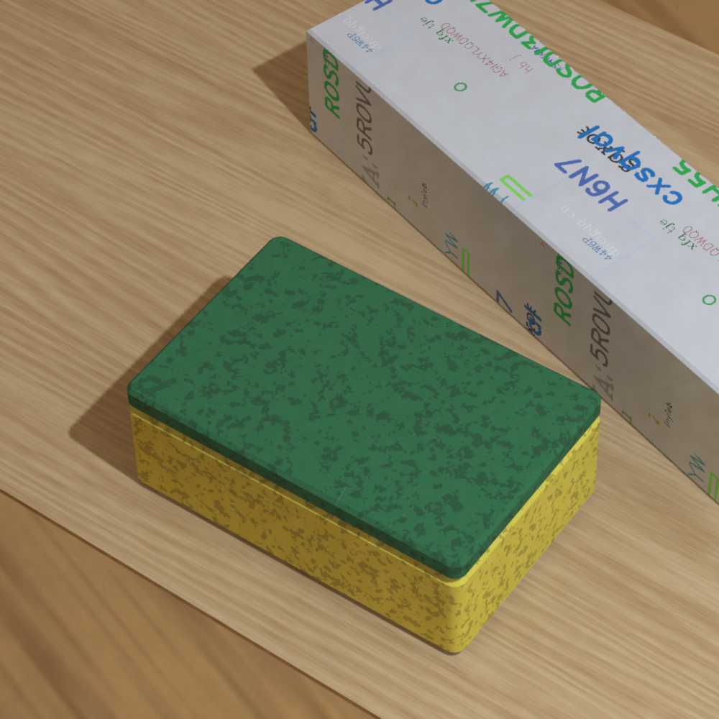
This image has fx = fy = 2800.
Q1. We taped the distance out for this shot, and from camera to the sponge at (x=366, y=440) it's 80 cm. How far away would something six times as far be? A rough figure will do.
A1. 480 cm

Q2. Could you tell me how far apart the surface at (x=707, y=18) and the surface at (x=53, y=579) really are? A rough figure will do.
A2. Roughly 32 cm

